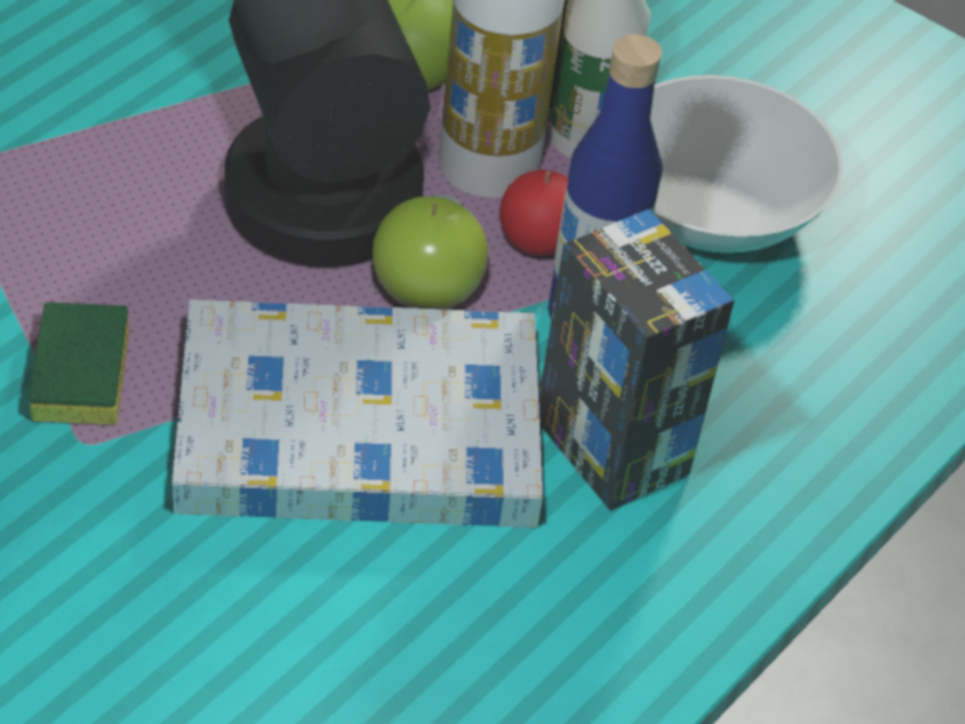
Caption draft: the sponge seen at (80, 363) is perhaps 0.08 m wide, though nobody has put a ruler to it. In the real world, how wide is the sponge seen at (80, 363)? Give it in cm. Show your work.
Distance: about 139.8 cm
Opposite edges: (34, 357), (123, 368)
Size in pixels = sqrt((123 - 34)^2 + (368 - 357)^2) = 90 px
Focal length: about 2110 px
True size = distance * size in pixels / focal length = 139.8 * 90 / 2110 = 6.0 cm
